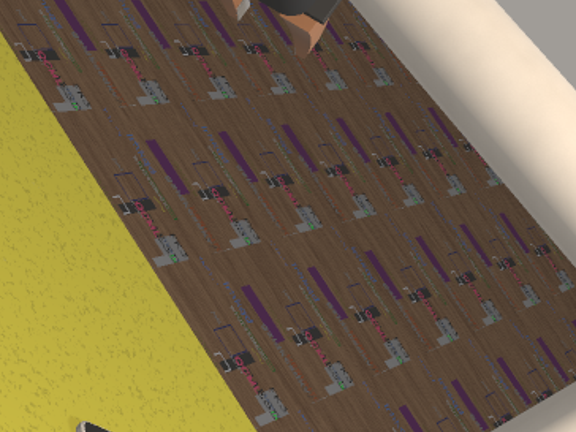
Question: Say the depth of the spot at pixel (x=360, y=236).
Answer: 4.64 m.

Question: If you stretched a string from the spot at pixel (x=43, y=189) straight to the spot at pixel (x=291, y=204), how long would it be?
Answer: 2.72 m.

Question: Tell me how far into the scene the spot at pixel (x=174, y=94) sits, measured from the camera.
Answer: 4.28 m.

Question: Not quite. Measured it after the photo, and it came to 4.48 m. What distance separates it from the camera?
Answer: 4.48 m.

